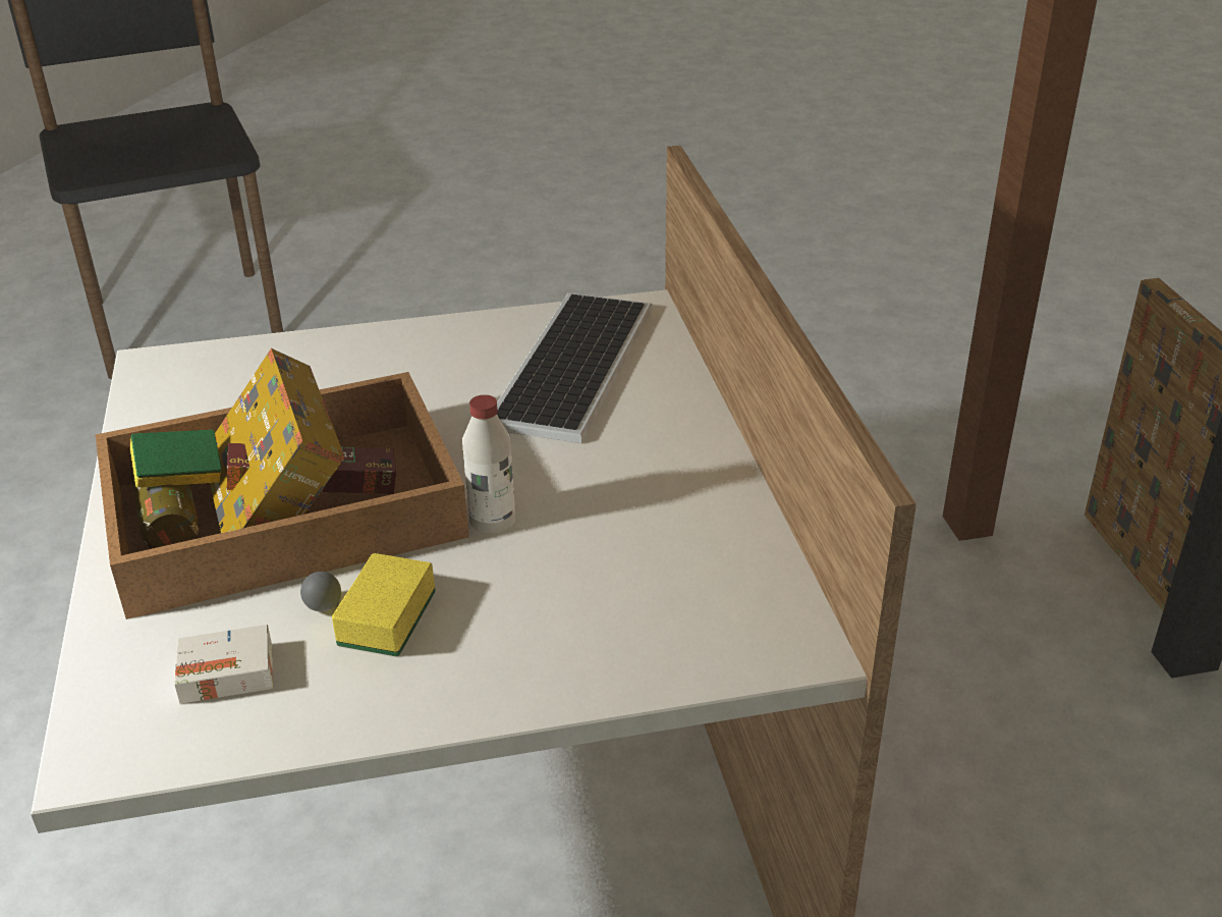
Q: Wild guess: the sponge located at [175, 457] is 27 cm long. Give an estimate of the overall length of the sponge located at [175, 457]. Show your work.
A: Depth ≈ 151.4 cm
Edges: (132, 460), (218, 455)
Size in pixels = √((218 - 132)² + (460 - 455)²) = 86 px
Focal length ≈ 1330 px
True size = depth × size in pixels / focal length = 151.4 × 86 / 1330 = 9.8 cm
